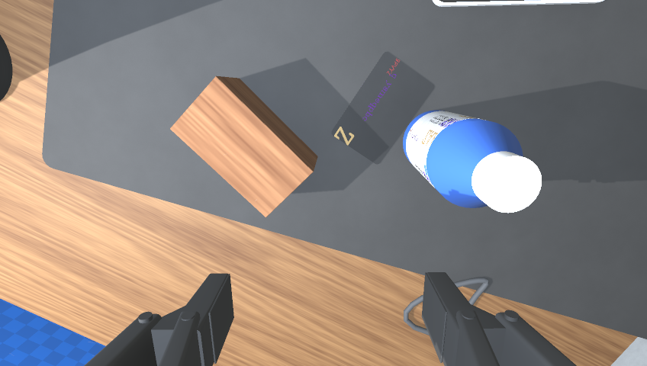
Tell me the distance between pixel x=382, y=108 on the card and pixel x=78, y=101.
11 in
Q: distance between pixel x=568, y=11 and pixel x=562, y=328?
12.1 in
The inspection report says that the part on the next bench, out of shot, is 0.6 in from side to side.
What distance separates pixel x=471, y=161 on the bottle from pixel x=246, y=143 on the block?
6.2 in
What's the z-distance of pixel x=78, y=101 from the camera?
12.8 in
